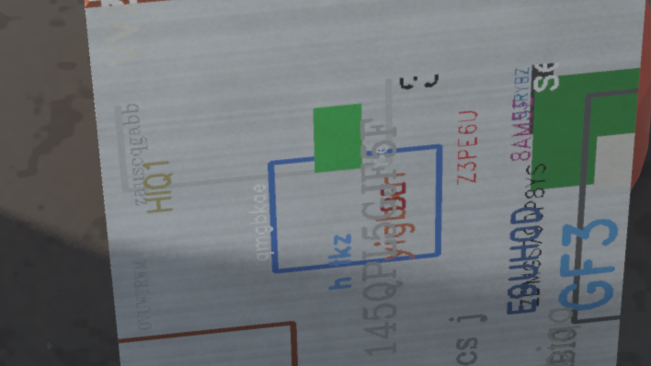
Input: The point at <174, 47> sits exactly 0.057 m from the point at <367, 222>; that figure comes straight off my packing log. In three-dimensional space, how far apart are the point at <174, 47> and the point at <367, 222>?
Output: 0.057 m
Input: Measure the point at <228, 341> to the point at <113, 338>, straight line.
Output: 0.11 m
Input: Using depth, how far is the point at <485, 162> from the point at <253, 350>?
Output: 0.061 m
